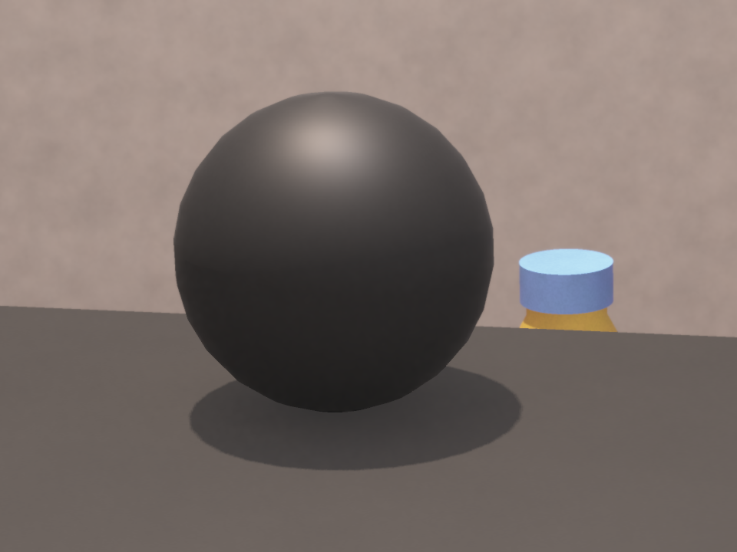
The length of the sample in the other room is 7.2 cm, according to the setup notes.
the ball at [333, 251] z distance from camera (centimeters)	49.1
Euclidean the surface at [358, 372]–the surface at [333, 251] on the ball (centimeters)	2.7
